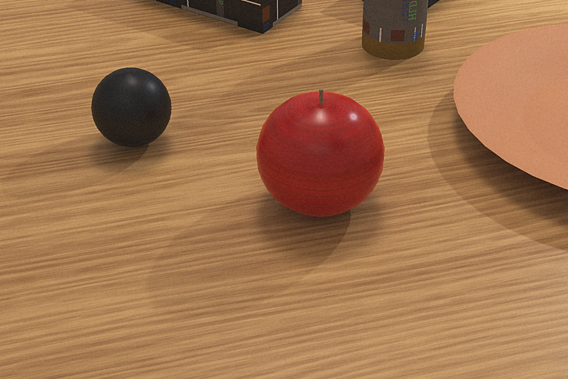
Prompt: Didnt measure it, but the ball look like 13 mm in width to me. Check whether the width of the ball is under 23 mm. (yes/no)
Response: no

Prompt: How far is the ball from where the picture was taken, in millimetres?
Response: 657 mm

